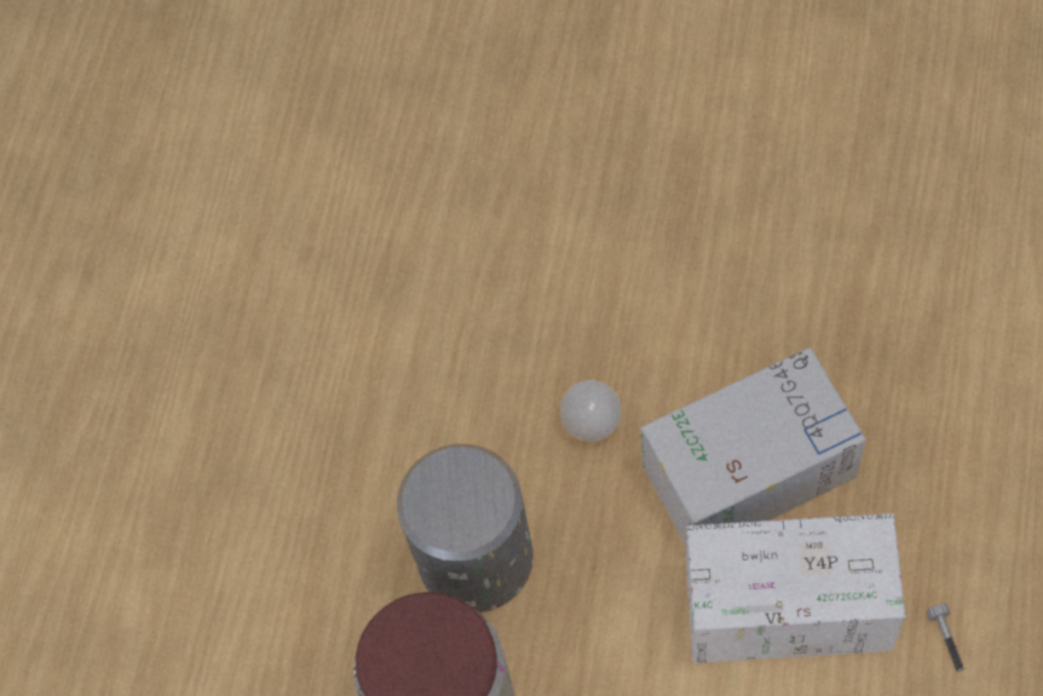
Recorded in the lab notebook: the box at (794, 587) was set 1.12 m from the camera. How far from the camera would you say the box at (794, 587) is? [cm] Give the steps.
Distance = 112.0 cm (as stated)
So the depth is 112.0 cm.
